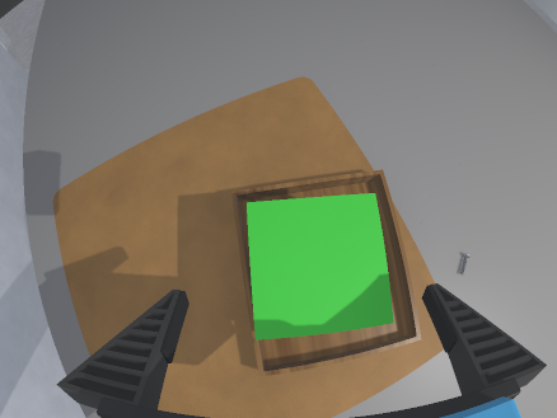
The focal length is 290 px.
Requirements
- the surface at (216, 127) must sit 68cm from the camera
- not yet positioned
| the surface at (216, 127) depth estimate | 22cm |
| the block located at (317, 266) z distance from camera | 12cm |
